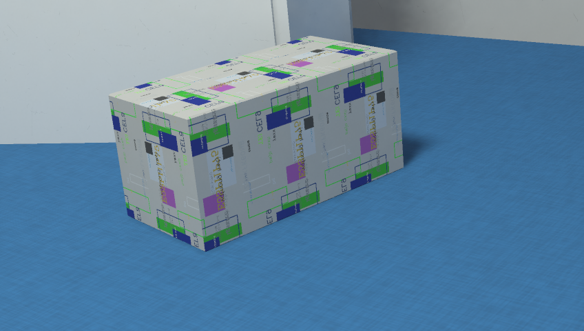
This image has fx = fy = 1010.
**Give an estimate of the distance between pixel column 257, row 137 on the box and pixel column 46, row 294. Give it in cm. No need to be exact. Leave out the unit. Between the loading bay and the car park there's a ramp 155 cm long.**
12

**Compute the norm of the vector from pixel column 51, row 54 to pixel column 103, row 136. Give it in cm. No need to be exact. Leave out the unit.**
6

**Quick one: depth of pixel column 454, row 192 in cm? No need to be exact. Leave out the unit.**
51

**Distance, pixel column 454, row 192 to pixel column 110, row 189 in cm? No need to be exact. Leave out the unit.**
19

